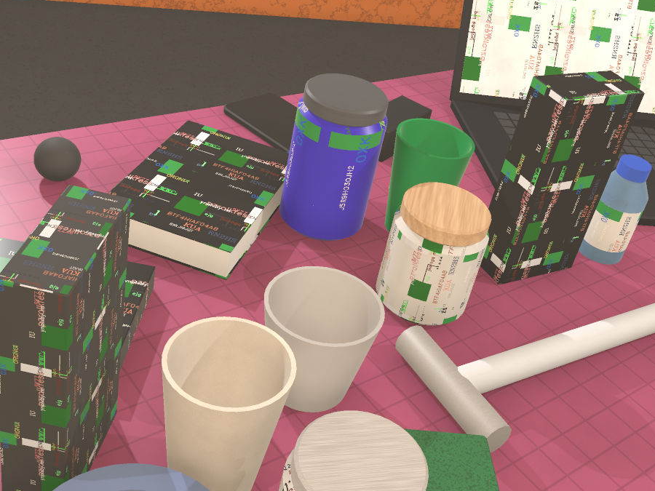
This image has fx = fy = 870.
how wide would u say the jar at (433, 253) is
3 inches

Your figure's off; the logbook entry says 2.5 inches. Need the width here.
2.5 inches

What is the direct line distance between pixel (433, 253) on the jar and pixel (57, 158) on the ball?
11.2 inches

